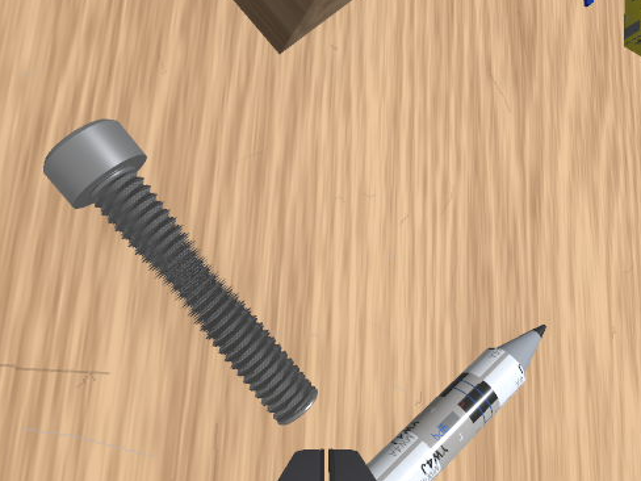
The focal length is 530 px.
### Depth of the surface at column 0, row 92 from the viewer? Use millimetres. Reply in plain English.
Close to 157 millimetres.

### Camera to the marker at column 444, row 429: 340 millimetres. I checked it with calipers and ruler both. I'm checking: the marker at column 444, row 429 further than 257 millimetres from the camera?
yes

